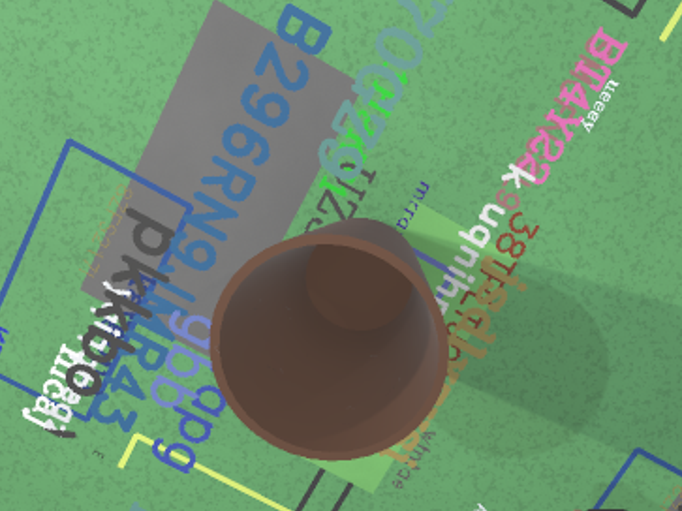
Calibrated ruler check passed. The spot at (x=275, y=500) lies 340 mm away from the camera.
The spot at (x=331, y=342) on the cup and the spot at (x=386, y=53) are 117 mm apart.
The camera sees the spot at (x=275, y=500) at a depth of 340 mm.
